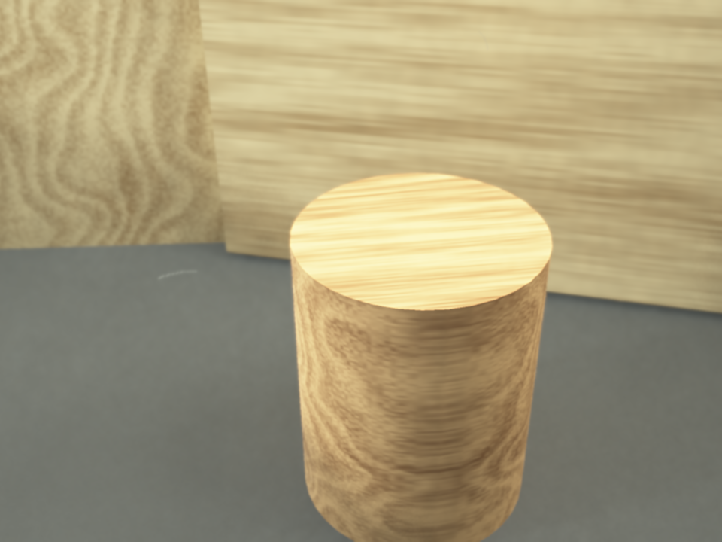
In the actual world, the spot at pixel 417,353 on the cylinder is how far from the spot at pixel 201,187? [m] 0.157
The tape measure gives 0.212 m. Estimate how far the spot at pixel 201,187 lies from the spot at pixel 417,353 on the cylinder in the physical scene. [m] 0.212
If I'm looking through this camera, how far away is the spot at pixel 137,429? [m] 0.321
